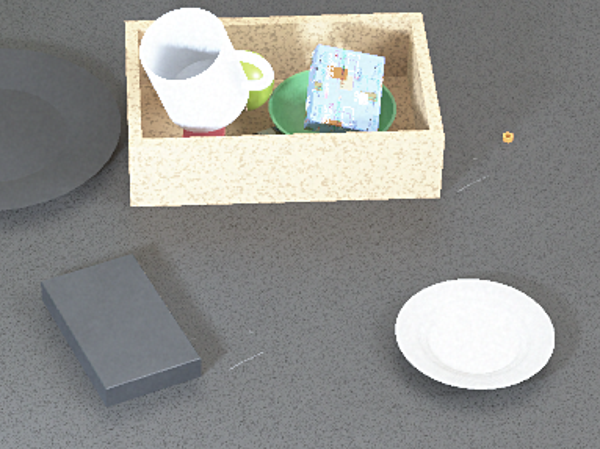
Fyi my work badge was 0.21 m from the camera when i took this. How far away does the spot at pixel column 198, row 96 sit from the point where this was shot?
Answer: roughly 2.34 m
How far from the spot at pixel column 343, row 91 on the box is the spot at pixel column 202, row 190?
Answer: roughly 0.17 m
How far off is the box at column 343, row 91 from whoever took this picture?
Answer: roughly 2.41 m
